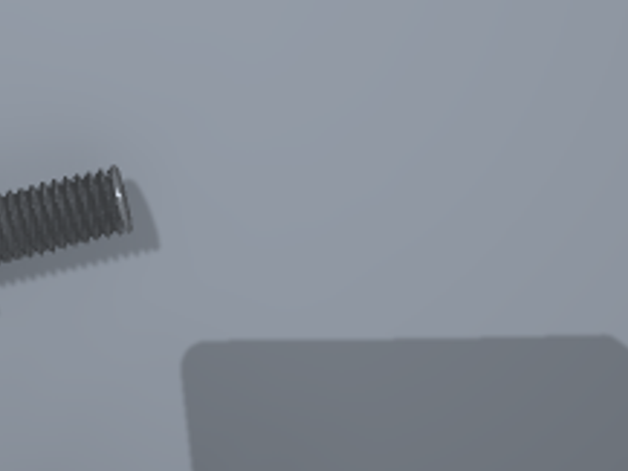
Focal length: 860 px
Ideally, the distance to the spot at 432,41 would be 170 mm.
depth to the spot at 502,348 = 116 mm
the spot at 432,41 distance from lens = 99 mm
